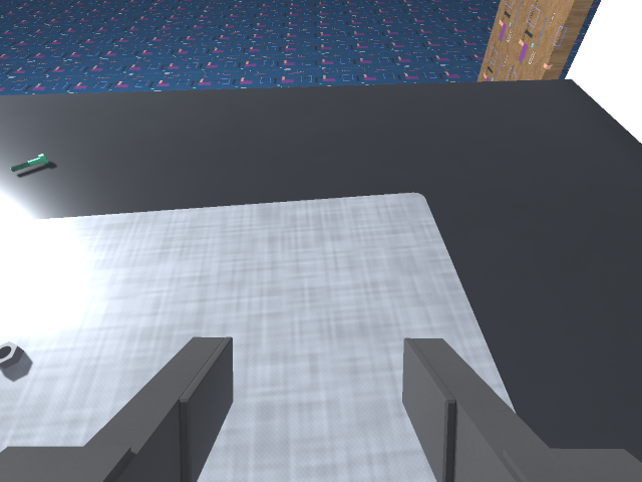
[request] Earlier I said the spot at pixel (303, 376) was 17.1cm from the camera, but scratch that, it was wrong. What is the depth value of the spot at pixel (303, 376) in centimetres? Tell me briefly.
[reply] Measured from the camera, the spot at pixel (303, 376) is 21.4cm away.
